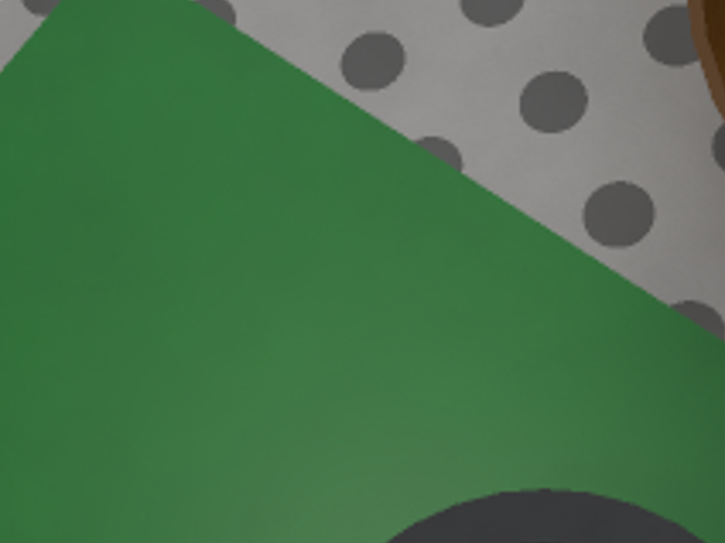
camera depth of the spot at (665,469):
0.234 metres
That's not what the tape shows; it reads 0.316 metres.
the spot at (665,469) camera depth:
0.316 metres
